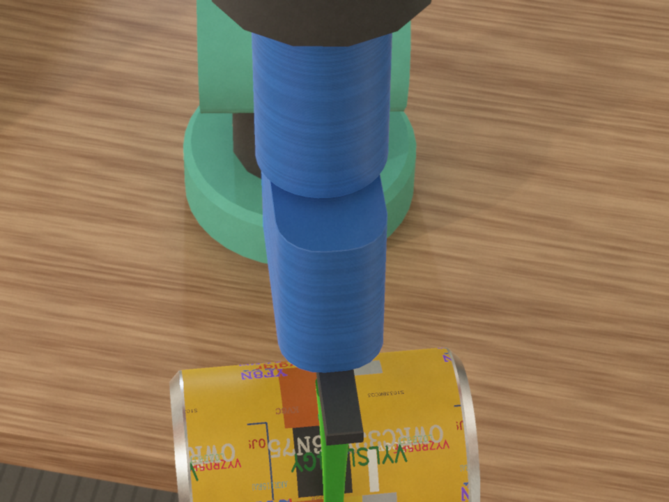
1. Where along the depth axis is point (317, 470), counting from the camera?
746mm
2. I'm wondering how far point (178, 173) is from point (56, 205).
66mm
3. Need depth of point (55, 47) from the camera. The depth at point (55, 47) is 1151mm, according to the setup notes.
1151mm
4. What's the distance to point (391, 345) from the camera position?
1015mm
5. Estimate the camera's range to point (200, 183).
1039mm
